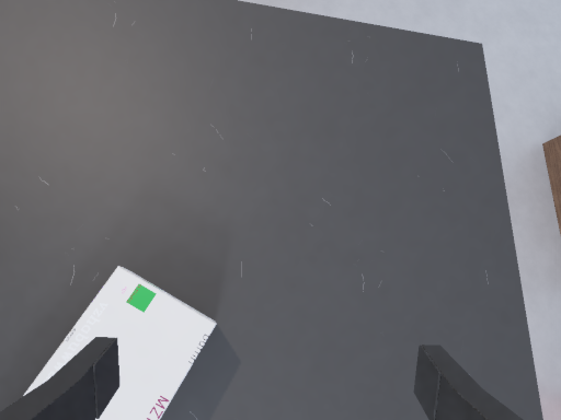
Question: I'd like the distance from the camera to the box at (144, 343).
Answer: ~24.1 cm.

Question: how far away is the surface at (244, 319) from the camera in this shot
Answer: ~29.9 cm.

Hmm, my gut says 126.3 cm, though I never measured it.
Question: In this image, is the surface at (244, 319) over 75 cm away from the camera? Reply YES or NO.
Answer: NO.

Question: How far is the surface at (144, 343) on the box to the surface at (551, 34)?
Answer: ~197.7 cm.

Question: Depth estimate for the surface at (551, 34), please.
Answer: ~151.5 cm.

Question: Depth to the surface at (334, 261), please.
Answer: ~32.8 cm.

